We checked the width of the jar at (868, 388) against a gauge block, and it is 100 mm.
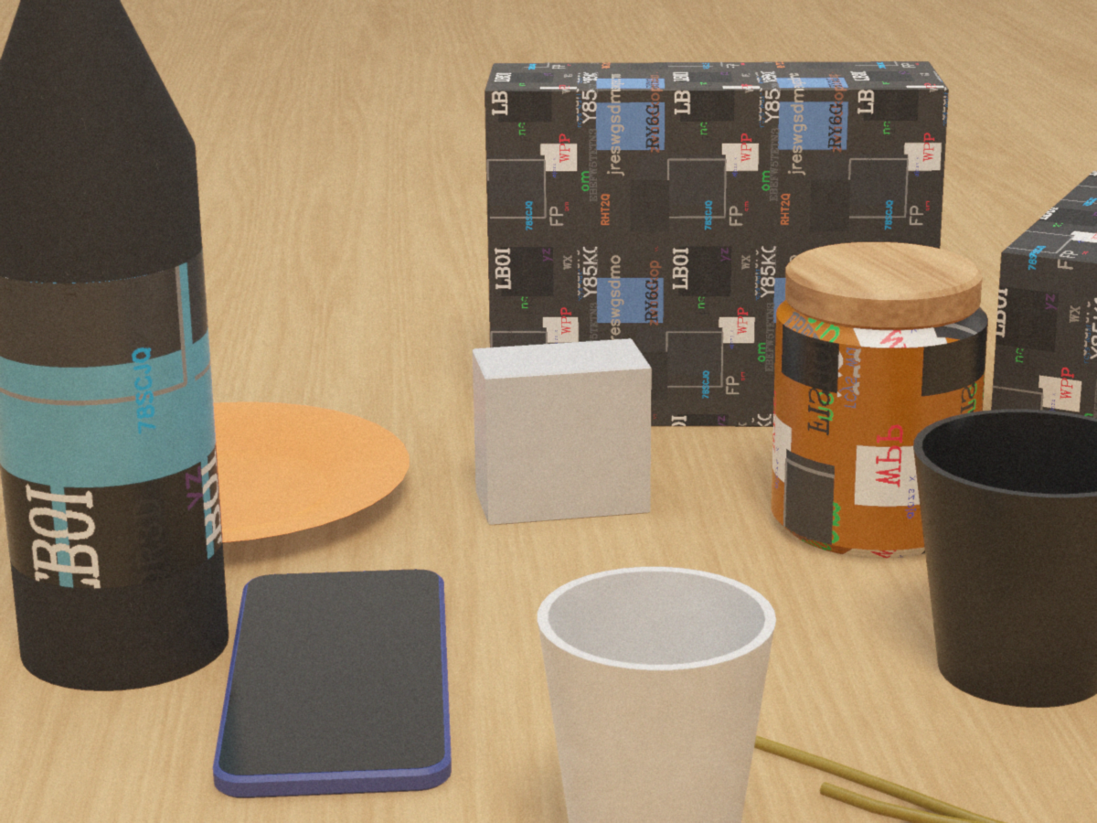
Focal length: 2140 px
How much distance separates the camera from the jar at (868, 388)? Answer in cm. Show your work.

Physical span = 10.0 cm (given)
Endpoints: (774, 396), (982, 403)
Apparent span = sqrt((982 - 774)^2 + (403 - 396)^2) = 208 px
Depth = focal length * physical span / apparent span = 2140 * 10.0 / 208 = 102.9 cm
